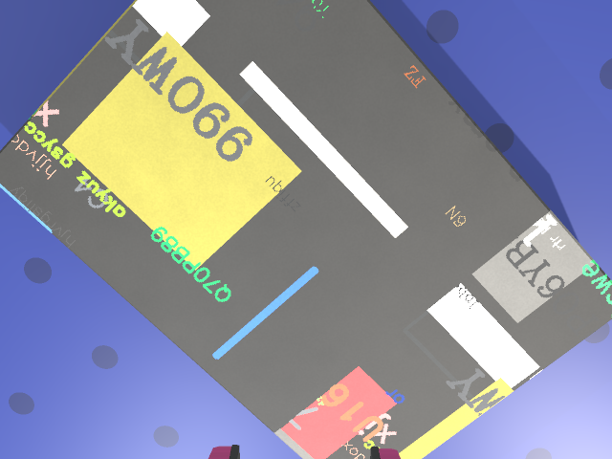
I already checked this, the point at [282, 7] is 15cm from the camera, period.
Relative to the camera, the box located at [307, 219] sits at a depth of 16.7cm.
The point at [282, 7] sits 15cm from the camera.
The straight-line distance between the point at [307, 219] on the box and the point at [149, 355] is 8.7cm.
